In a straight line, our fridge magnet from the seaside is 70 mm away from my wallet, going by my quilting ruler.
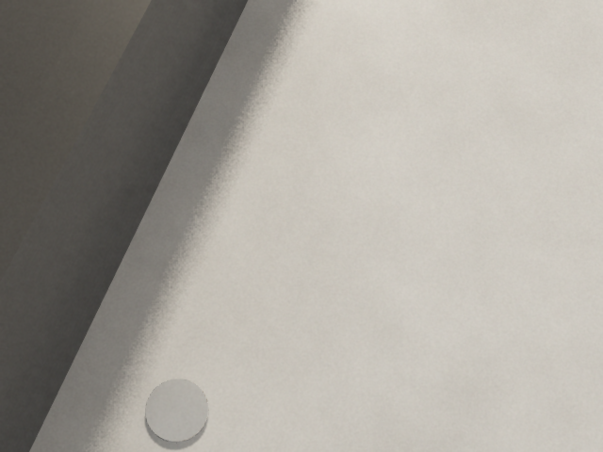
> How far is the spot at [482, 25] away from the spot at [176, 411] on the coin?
A straight line from the spot at [176, 411] on the coin to the spot at [482, 25] would be 170 mm long.
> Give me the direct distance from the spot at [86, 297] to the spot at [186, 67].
A string stretched from the spot at [86, 297] to the spot at [186, 67] would measure 76 mm.
